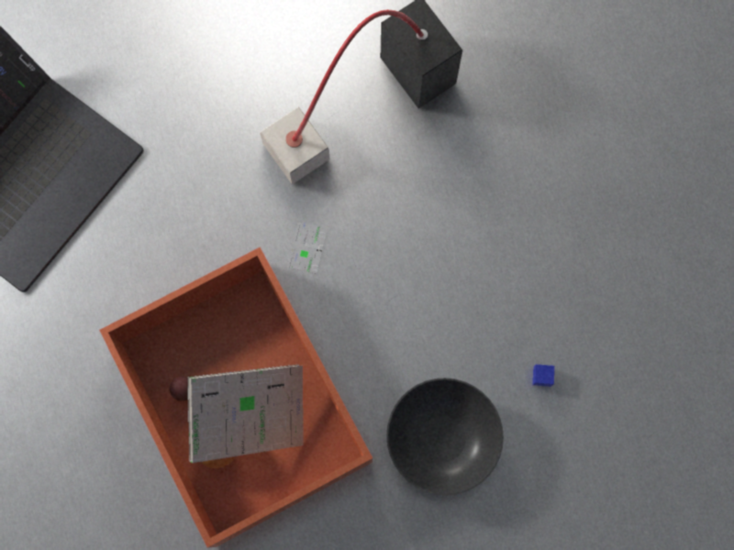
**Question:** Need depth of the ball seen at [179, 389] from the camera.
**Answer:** 204 cm

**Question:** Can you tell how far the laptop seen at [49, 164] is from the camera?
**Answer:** 216 cm

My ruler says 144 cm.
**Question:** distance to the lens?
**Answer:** 144 cm

